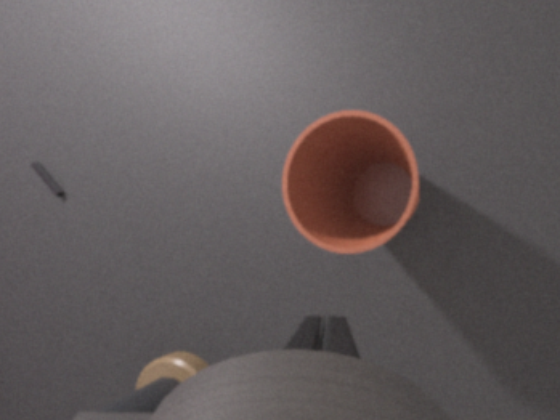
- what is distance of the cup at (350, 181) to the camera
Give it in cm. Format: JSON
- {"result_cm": 30.3}
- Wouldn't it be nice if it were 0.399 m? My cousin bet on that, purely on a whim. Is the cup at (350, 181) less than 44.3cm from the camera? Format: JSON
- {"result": true}
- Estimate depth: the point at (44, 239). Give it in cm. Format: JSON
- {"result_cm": 49.1}
